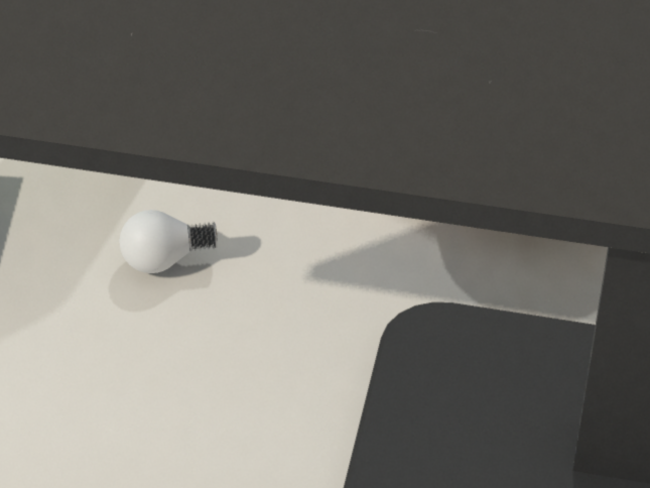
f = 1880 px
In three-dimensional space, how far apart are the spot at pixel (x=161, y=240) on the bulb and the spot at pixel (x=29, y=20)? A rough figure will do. 8 in
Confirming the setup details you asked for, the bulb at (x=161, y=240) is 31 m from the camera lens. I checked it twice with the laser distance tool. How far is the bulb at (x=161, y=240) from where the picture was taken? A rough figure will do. 31 m can't be right. It looks like about 31 in.
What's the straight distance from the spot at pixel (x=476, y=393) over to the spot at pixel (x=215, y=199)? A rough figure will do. 6 in
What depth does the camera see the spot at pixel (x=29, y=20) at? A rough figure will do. 24 in
